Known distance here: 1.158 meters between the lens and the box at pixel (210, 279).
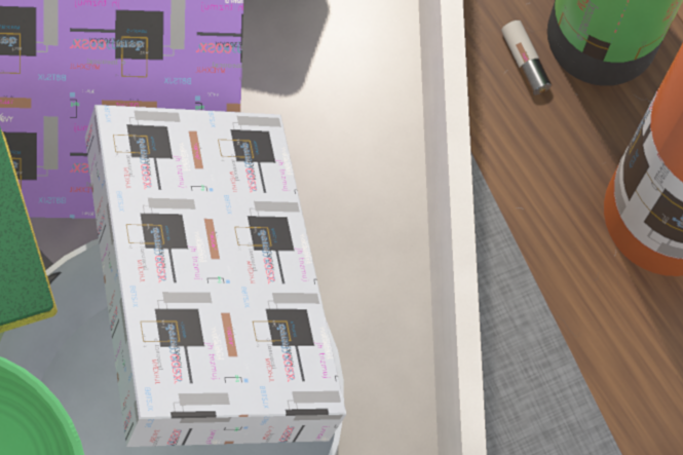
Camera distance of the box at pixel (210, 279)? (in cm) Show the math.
Distance ≈ 115.8 cm (given)
Answer: 115.8 cm
